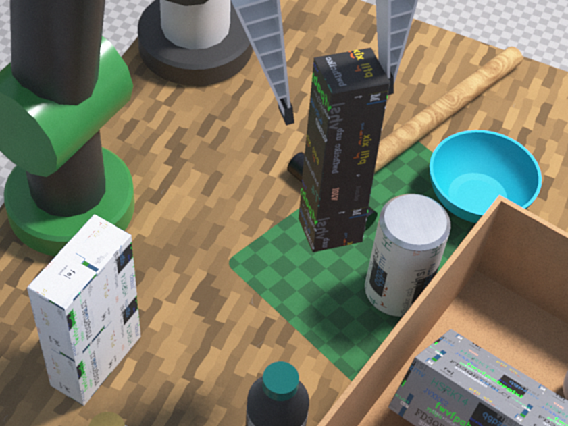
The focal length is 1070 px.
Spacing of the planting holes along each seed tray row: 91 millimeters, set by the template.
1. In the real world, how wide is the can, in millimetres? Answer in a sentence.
I'd put it at 64 millimeters.
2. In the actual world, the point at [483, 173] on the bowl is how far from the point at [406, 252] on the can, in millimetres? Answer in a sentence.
I get 244 millimeters.
